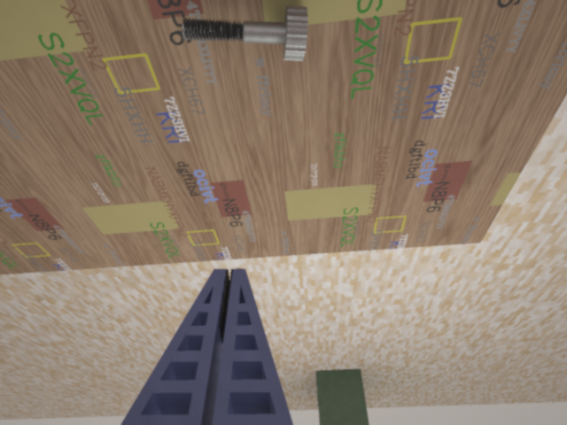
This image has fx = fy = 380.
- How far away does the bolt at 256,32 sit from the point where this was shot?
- 21.6 cm
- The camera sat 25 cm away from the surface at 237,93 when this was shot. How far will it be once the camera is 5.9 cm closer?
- 19.1 cm
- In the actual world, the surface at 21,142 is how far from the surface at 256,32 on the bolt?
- 19.9 cm
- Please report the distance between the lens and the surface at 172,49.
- 22.4 cm
